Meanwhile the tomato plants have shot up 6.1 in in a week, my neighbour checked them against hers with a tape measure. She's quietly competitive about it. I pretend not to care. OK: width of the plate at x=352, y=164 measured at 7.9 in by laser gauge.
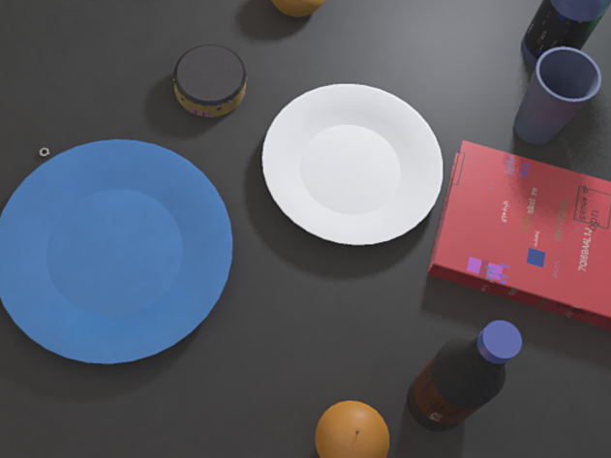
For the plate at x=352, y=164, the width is 7.9 in.
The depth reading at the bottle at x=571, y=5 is 37.6 in.
